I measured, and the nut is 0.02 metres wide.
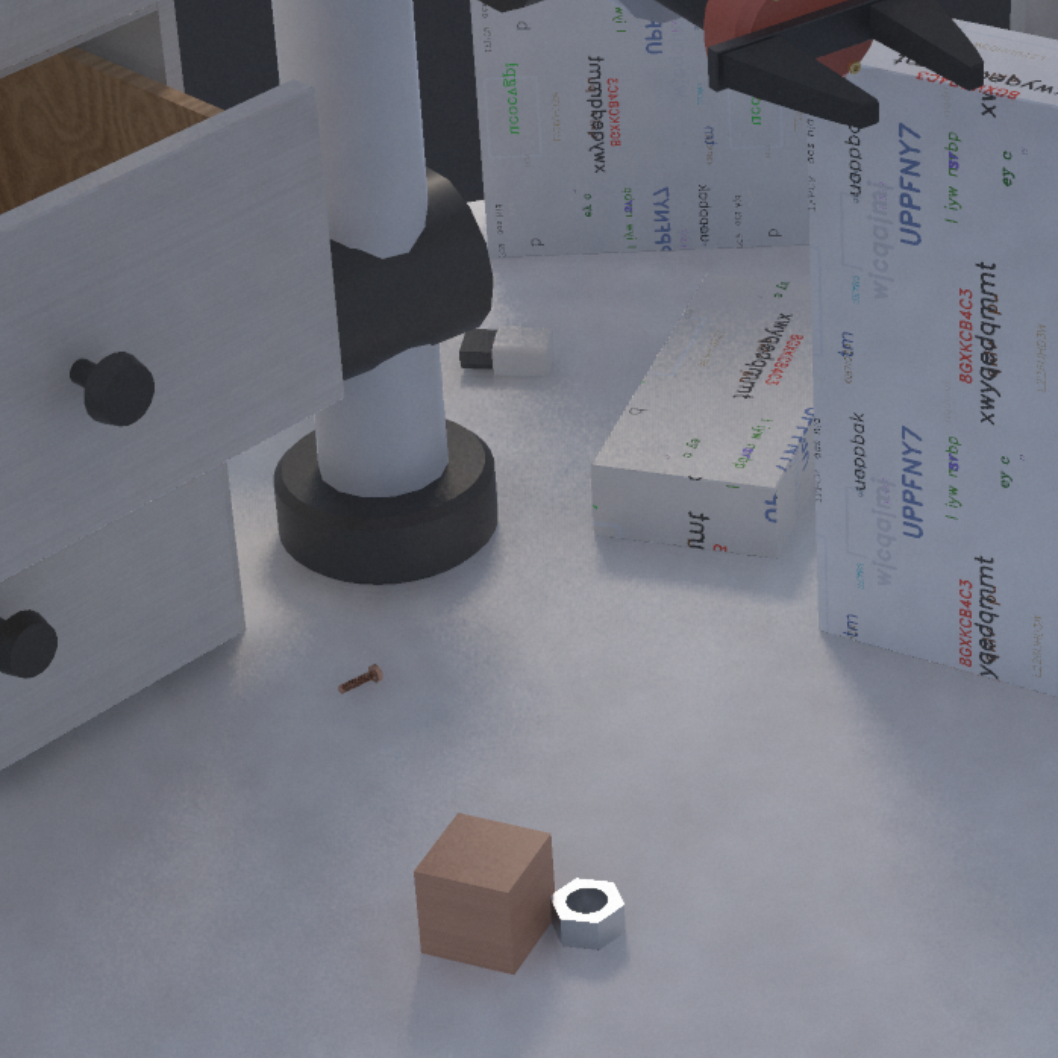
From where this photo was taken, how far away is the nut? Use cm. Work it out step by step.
Actual size ~ 2.0 cm (given)
Edges: (552, 914), (623, 914)
Apparent size = 623 - 552 = 71 px
Focal length ~ 3990 px
Distance from the camera = focal length * actual size / apparent size = 3990 * 2.0 / 71 = 112.4 cm
